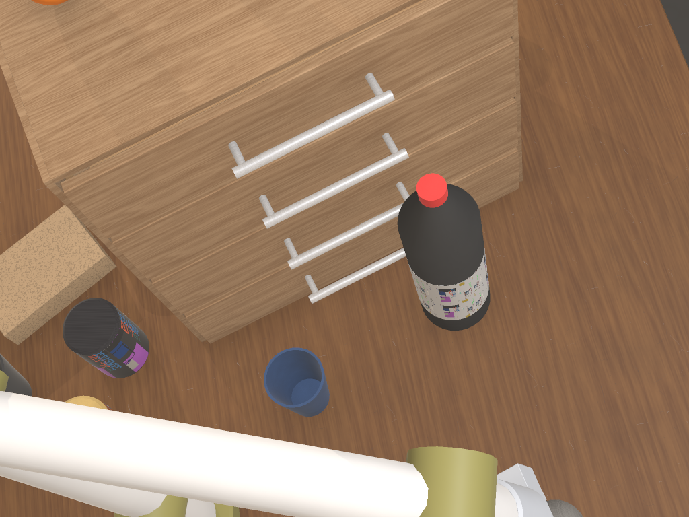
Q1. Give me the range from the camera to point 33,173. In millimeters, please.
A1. 1441

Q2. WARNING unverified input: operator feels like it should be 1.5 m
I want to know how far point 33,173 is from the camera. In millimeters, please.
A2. 1441

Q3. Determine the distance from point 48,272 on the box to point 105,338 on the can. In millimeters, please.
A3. 187

